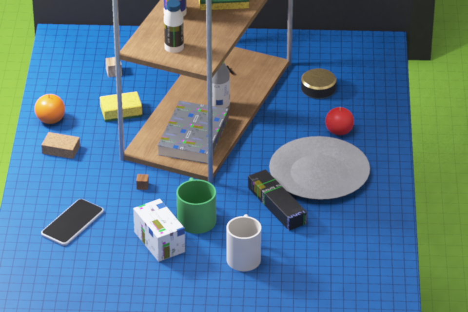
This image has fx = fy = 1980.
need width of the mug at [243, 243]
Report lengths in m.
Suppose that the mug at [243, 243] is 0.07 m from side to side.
I'll go with the given 0.07 m.
